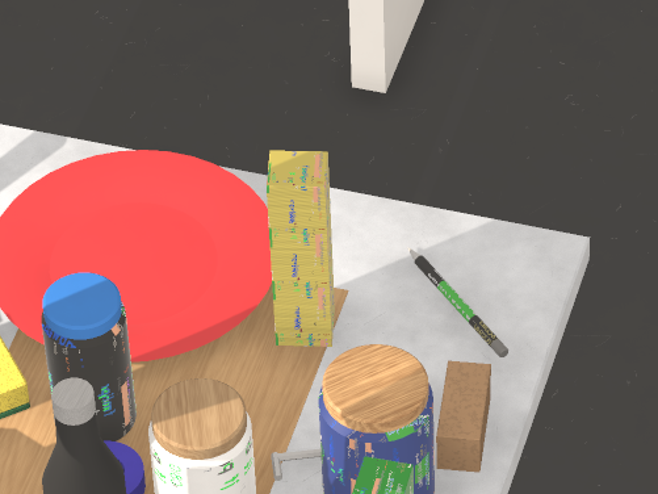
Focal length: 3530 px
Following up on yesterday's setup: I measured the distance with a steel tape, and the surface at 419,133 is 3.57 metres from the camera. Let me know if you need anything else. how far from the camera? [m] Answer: The depth is 3.57 metres.
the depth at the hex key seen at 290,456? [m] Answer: The depth is 2.28 metres.
